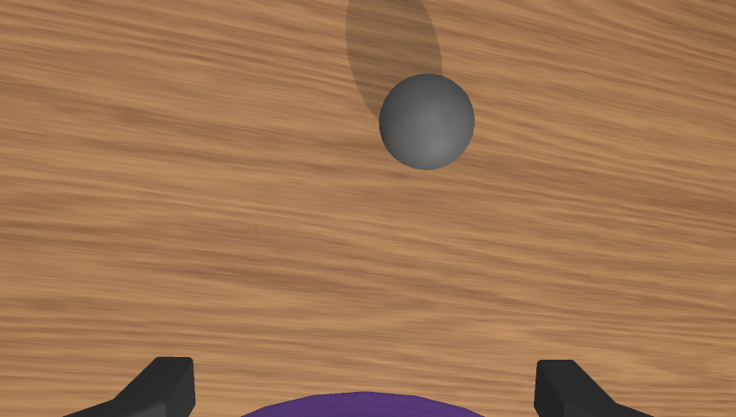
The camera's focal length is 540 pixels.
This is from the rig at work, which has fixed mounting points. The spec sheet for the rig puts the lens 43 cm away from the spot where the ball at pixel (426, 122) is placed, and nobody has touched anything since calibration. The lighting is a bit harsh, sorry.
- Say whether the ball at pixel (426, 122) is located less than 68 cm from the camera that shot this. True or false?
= true
